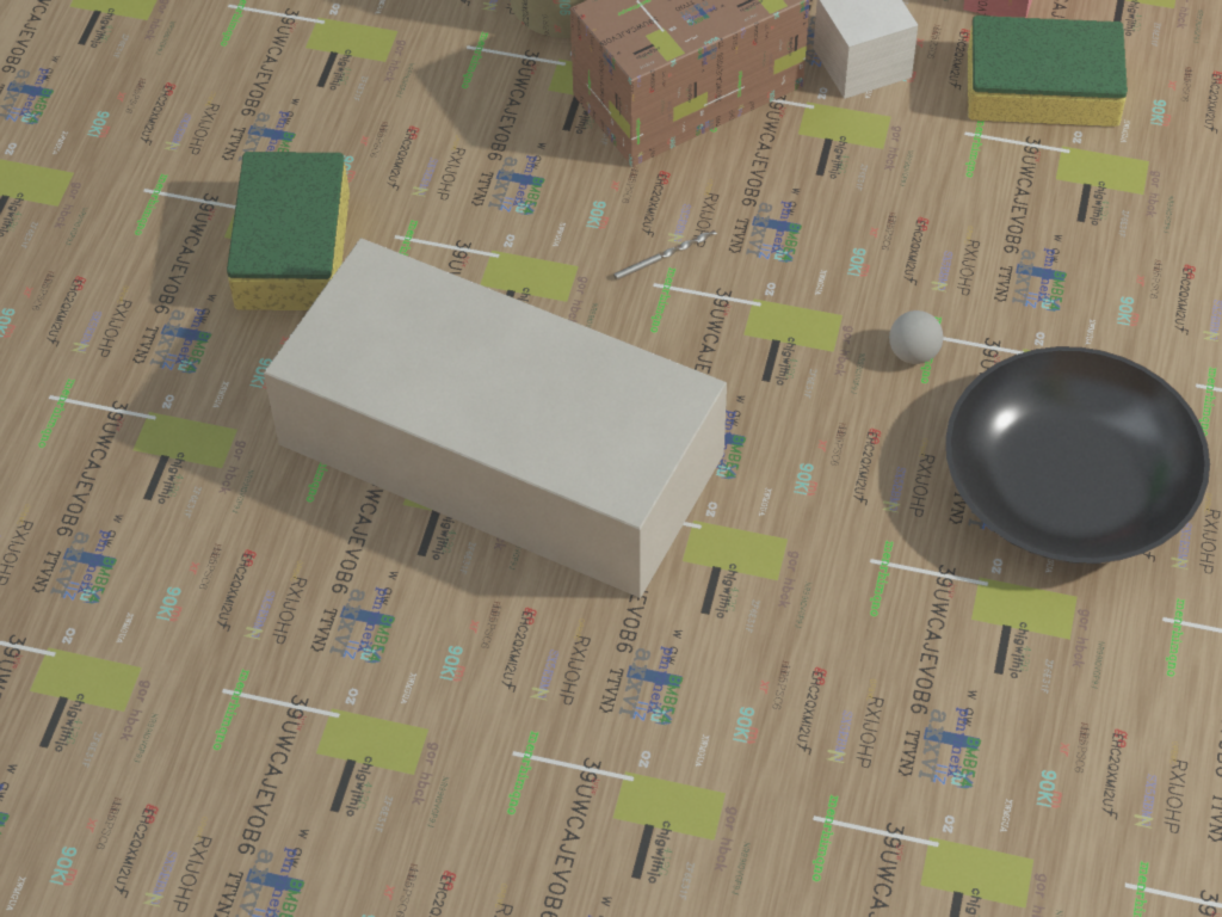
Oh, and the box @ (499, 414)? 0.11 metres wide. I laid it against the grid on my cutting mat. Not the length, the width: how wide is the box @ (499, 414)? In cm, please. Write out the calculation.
Real size = 11.0 cm, as given
So the width is 11.0 cm.
